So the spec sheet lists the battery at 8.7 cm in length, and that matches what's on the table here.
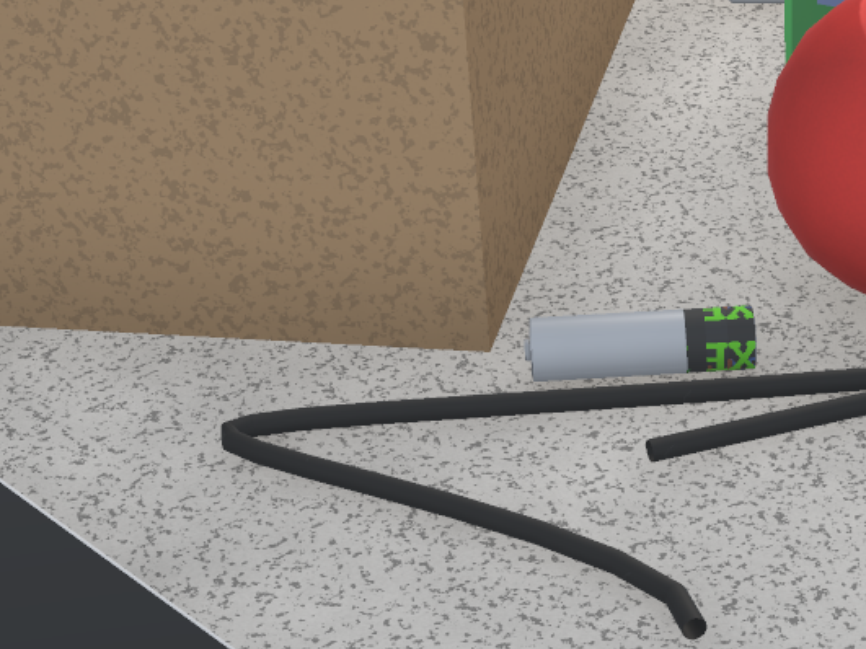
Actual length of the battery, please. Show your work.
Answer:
Physical span = 8.7 cm (from the question)
No estimate is needed, so the answer is 8.7 cm.
